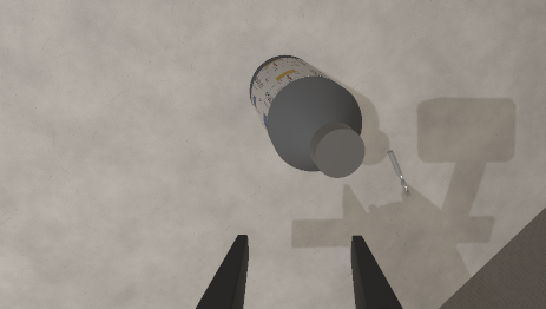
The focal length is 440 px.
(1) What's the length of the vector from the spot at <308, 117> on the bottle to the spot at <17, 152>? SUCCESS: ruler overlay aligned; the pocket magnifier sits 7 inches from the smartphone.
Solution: 10.4 inches
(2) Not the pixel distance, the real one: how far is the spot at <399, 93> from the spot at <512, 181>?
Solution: 7.2 inches
